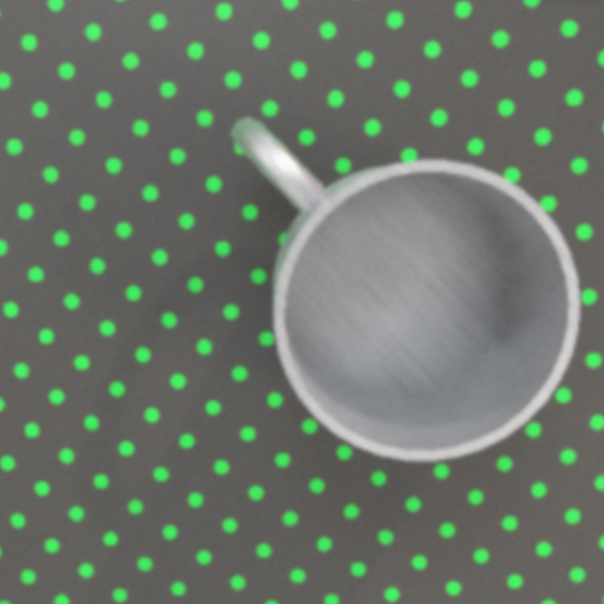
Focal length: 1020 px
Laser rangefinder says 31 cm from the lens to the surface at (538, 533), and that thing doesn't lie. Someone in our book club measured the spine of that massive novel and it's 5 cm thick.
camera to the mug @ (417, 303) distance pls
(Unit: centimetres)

The distance between the lens and the mug @ (417, 303) is 29.8 cm.

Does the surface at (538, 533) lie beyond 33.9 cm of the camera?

Nope

